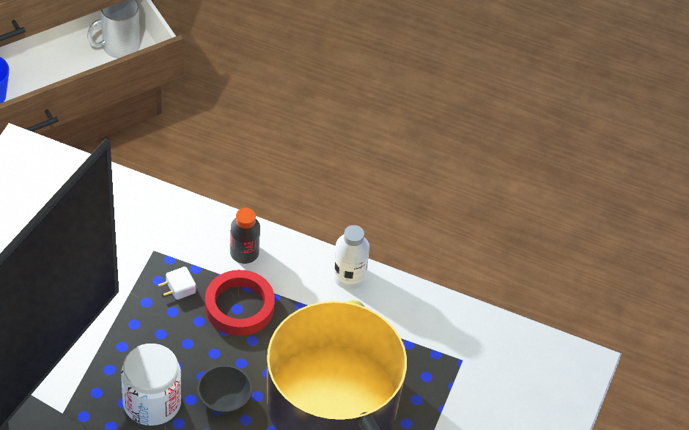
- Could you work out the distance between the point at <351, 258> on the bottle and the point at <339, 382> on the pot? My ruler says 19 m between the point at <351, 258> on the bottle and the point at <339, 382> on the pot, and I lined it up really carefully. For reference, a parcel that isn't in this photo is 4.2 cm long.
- That 19 m doesn't fit this picture. I'd estimate 19 cm.
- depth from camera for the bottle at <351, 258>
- about 280 cm
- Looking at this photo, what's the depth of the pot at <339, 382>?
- about 275 cm
